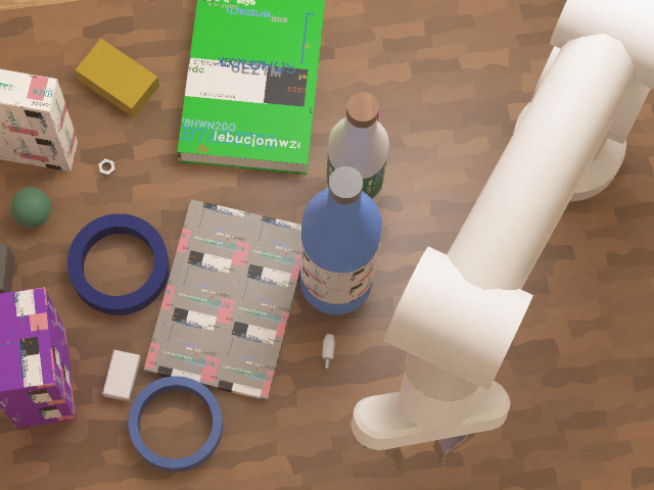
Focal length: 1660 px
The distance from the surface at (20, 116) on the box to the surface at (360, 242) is 0.37 meters.
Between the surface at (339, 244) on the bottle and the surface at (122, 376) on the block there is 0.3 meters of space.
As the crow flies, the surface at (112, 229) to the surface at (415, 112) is 0.35 meters.
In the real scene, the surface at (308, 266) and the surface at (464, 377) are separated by 0.27 meters, point to point.
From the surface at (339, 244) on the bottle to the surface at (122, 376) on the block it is 0.3 meters.
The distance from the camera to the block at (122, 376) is 1.68 meters.
